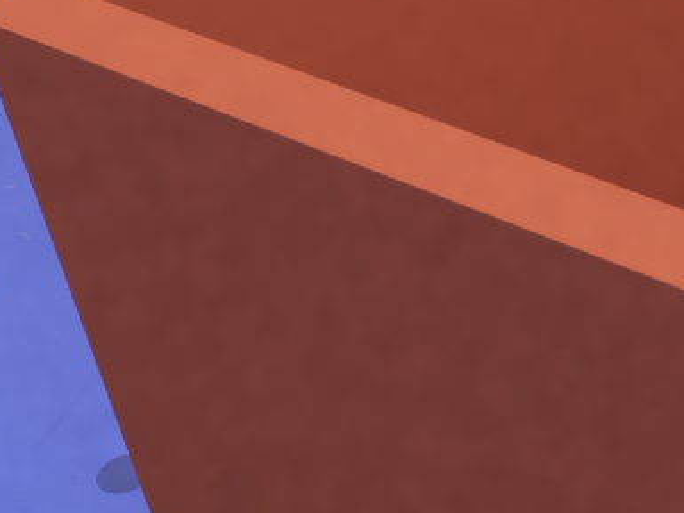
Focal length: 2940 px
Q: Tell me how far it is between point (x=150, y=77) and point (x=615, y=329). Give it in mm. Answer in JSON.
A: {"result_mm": 80}
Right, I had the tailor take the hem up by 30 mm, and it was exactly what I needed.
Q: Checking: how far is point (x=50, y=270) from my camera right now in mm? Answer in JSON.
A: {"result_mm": 568}
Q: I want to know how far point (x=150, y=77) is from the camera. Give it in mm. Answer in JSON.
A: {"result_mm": 383}
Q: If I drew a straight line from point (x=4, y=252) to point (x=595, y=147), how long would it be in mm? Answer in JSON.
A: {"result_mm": 137}
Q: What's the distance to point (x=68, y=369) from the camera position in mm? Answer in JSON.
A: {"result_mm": 541}
